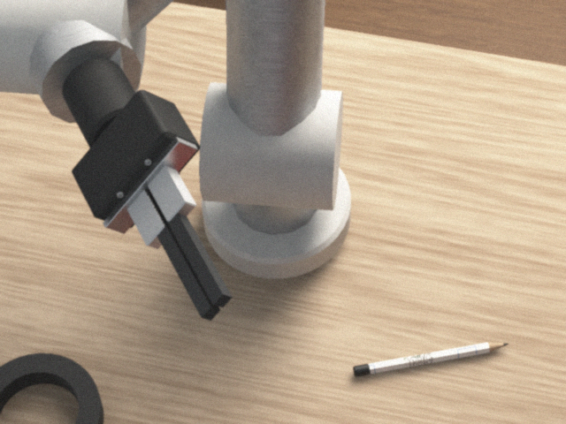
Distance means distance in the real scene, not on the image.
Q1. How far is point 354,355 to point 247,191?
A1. The straight-line distance between point 354,355 and point 247,191 is 0.19m.

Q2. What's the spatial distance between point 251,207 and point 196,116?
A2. The straight-line distance between point 251,207 and point 196,116 is 0.19m.

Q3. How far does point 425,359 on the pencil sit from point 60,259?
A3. In the real scene, point 425,359 on the pencil and point 60,259 are separated by 0.37m, point to point.

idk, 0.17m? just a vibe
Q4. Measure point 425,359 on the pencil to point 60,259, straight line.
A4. As the crow flies, point 425,359 on the pencil to point 60,259 is 0.37m.

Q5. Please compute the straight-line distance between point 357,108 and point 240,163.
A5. The straight-line distance between point 357,108 and point 240,163 is 0.25m.

